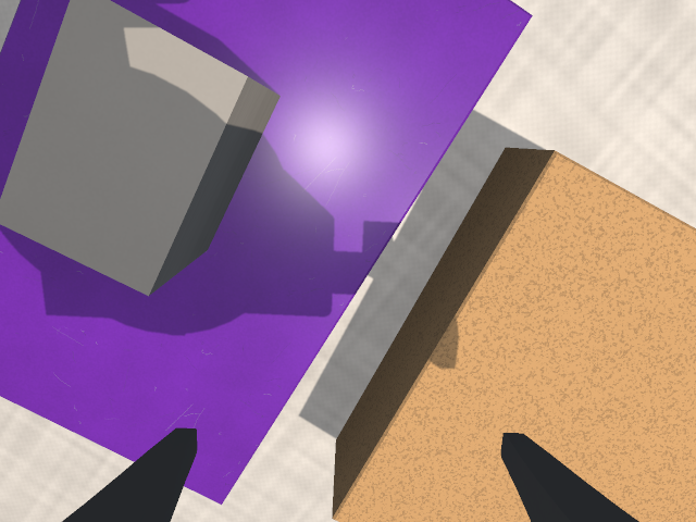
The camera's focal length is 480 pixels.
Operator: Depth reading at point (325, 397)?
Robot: ~199 millimetres.
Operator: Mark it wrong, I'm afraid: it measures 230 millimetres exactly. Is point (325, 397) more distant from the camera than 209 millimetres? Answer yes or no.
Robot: Yes.
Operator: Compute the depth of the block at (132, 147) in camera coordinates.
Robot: ~111 millimetres.
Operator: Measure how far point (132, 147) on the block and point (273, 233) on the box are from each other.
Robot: ~64 millimetres.
